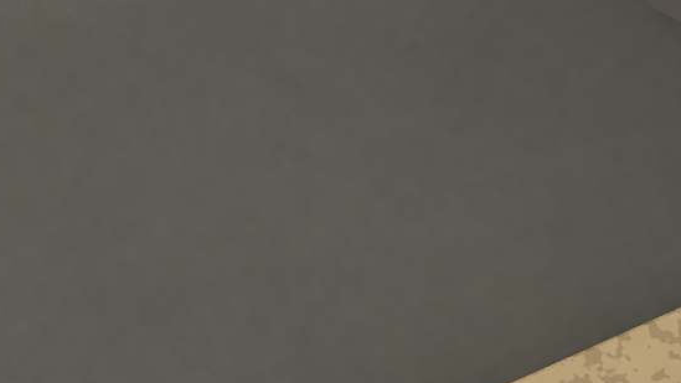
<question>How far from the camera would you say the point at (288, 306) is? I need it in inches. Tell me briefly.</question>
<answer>Approximately 17.1in.</answer>
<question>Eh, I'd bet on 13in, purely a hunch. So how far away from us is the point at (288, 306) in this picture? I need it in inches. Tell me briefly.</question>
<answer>17.1in or so.</answer>
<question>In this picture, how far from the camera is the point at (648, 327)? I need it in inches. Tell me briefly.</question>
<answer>Depth: 15.5in.</answer>
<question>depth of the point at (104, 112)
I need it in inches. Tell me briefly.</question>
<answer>Depth: 18in.</answer>
